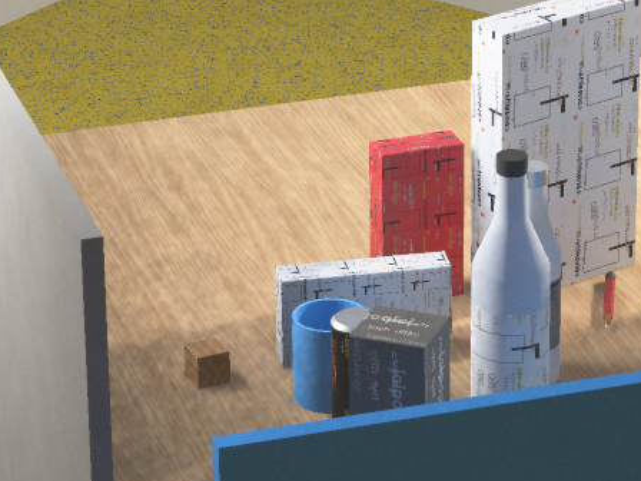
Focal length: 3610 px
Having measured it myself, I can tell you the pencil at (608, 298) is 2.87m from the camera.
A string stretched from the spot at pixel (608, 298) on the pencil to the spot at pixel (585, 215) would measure 0.07m.
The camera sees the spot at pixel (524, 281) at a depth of 2.59m.
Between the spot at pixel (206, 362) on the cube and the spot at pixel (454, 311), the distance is 0.23m.
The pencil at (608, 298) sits 2.87m from the camera.
